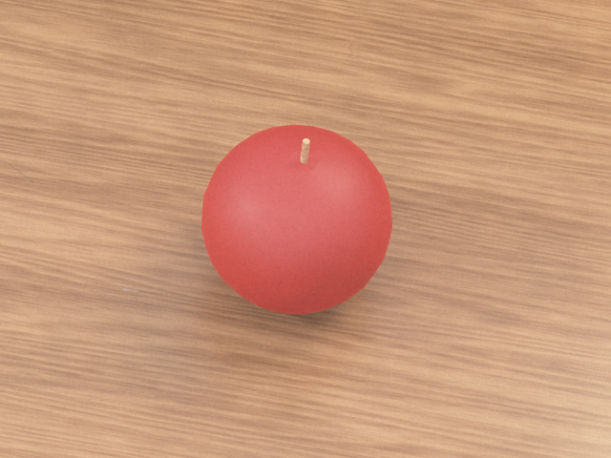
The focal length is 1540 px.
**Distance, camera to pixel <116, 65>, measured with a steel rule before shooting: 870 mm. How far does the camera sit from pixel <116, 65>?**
870 mm.

